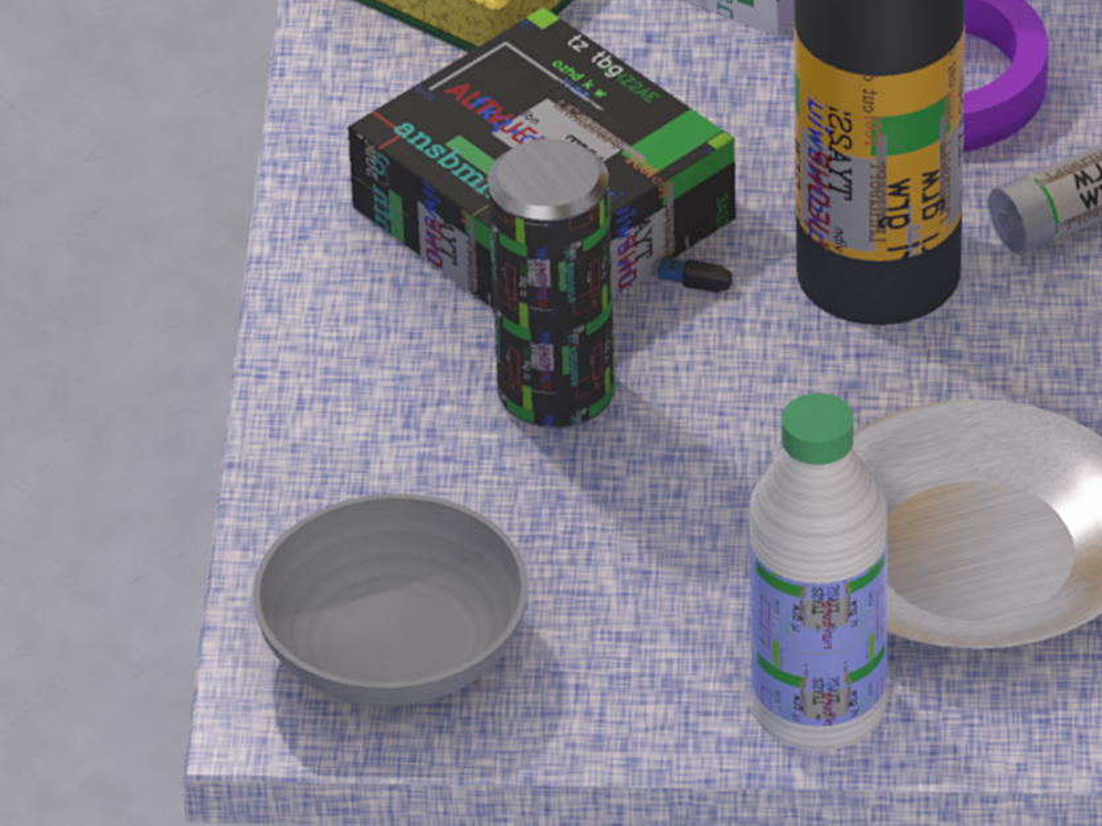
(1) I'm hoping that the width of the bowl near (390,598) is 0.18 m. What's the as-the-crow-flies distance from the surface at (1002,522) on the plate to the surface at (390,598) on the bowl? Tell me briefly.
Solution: Straight line: 0.27 m.
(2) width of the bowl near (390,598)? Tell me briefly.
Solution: Somewhere near 0.12 m.
